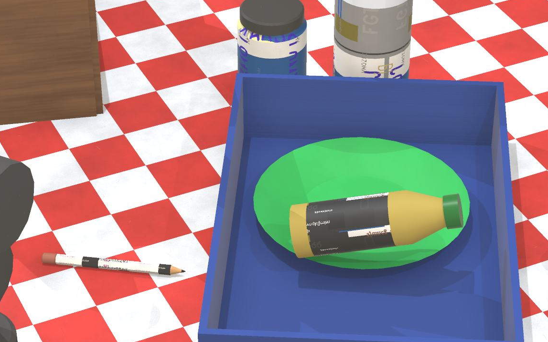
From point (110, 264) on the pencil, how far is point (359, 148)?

~0.9 feet

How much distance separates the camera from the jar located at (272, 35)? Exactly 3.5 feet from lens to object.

3.5 feet

